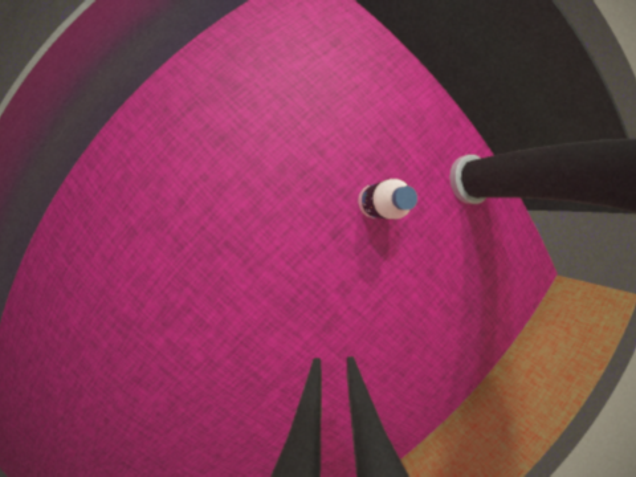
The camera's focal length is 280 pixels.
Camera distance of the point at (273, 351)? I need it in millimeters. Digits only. 439
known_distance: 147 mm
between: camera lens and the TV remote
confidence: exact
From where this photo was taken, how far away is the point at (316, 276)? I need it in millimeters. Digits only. 440
